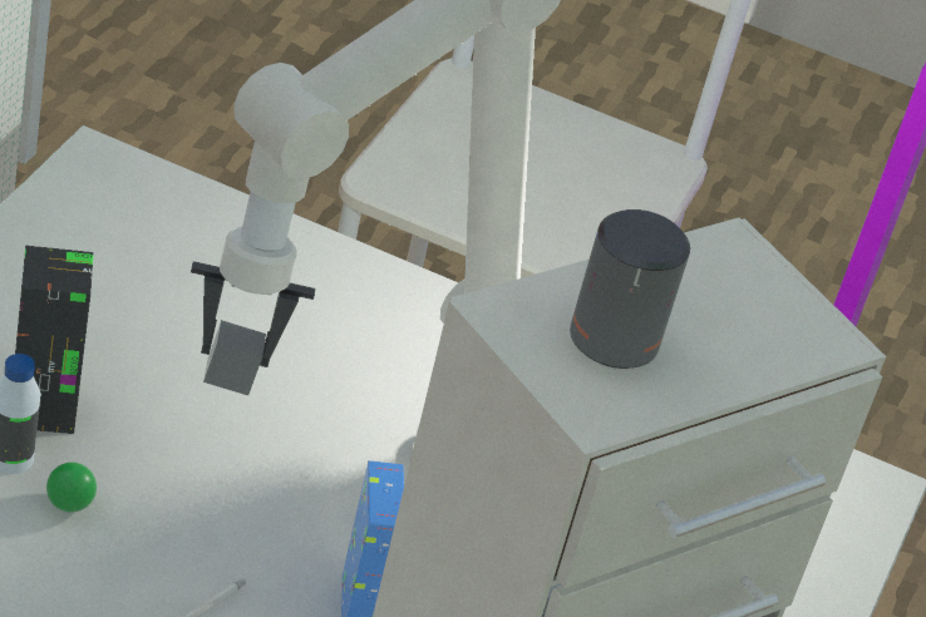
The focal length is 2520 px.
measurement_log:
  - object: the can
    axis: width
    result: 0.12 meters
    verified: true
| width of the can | 0.12 meters |
